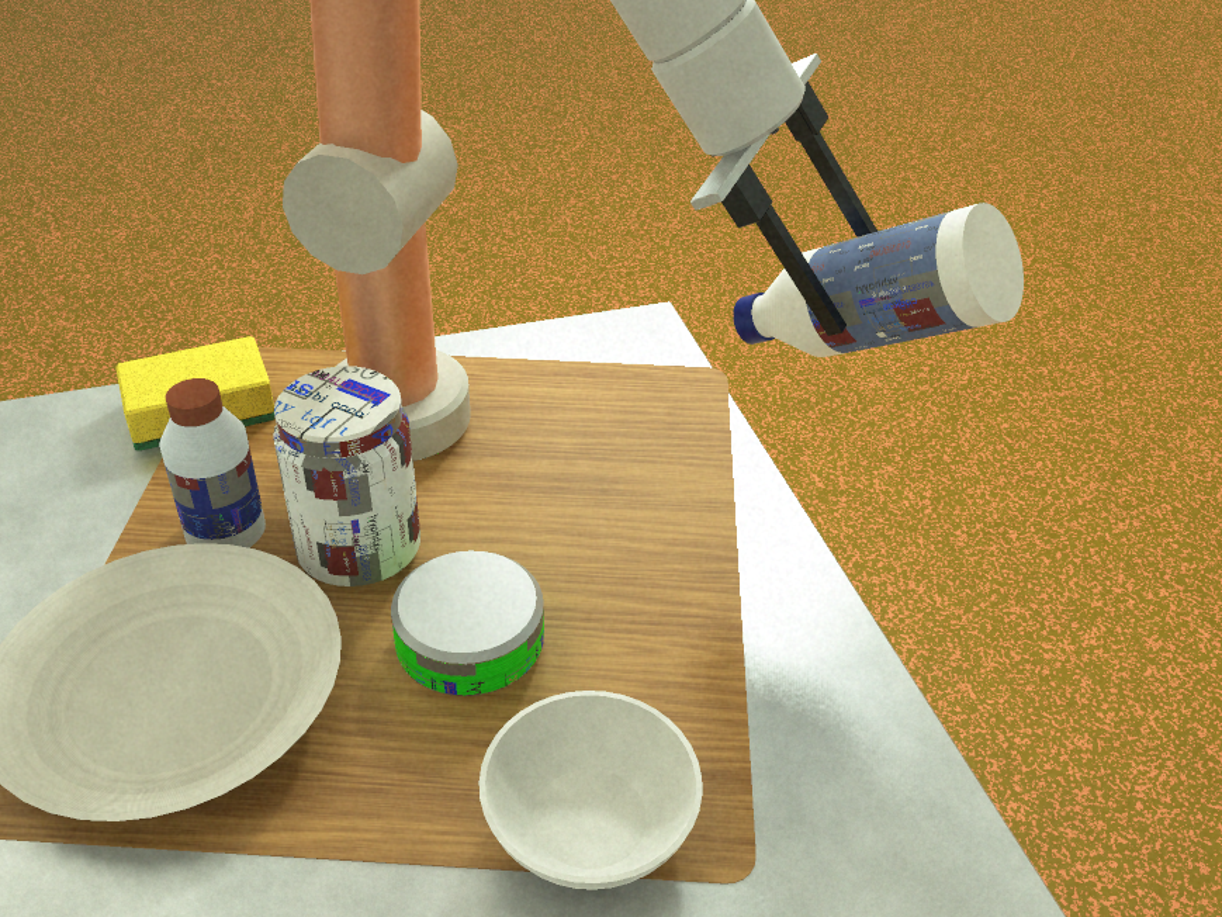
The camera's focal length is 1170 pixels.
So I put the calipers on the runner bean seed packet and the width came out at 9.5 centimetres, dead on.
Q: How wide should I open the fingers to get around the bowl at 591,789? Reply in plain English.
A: The bowl at 591,789 measures 10.2 centimetres across.
